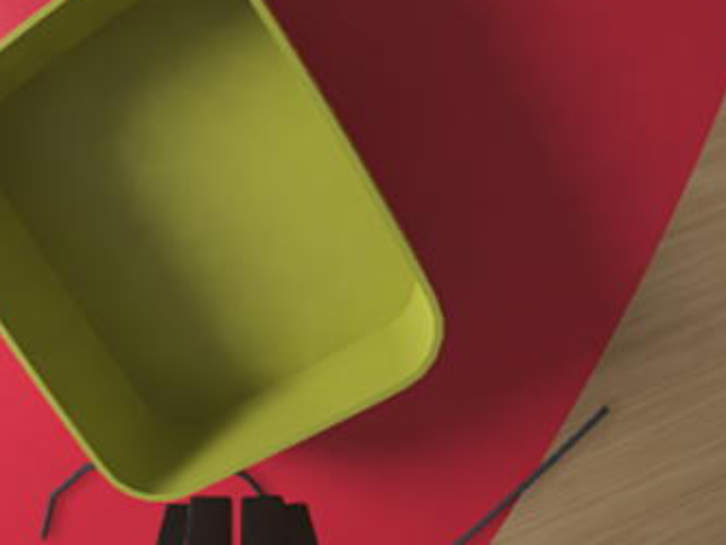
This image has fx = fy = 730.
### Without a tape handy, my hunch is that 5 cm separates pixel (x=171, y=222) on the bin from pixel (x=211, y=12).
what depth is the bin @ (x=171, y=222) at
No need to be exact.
25 cm.

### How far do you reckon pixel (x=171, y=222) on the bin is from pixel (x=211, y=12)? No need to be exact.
7 cm.

